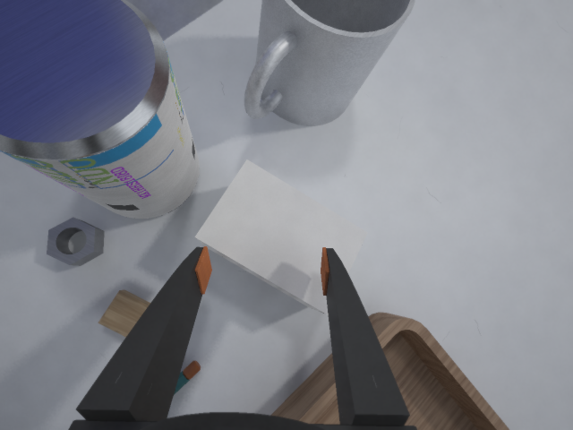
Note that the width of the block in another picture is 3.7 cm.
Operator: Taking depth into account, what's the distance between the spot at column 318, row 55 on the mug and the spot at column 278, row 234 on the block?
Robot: 10.5 cm.
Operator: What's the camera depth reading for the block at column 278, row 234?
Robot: 16.7 cm.
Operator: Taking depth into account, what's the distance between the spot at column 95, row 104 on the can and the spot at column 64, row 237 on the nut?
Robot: 12.3 cm.
